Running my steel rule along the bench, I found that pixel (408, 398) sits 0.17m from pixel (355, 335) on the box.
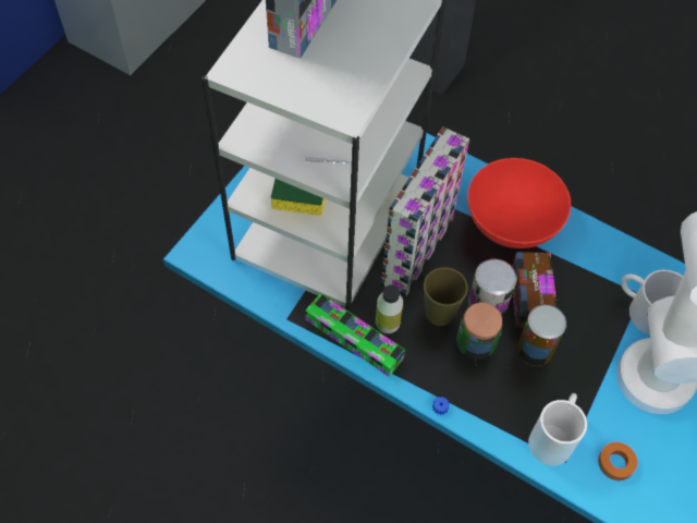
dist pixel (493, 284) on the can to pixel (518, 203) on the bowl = 0.33m
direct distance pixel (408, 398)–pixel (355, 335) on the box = 0.17m
